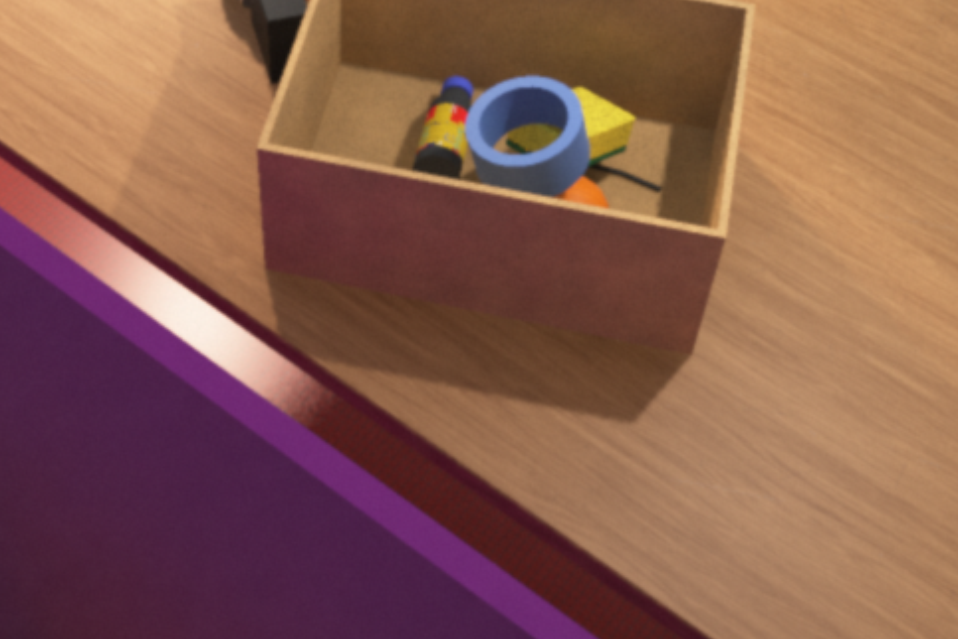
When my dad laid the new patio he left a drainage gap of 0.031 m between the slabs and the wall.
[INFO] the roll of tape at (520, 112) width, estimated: 0.1 m
